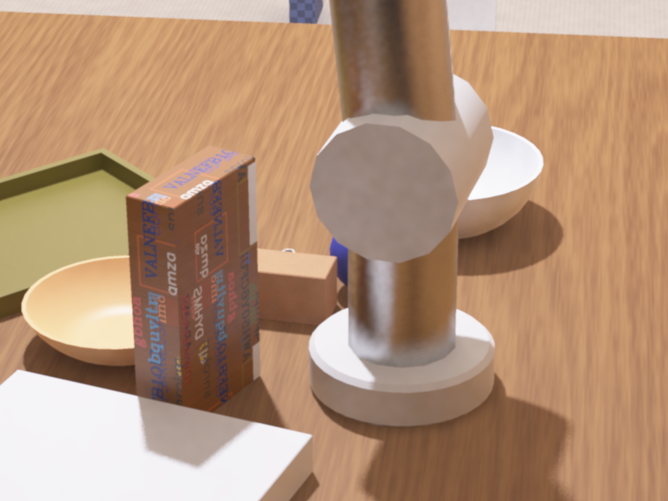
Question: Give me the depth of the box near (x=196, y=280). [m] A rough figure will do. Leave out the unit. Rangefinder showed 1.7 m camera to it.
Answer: 1.7

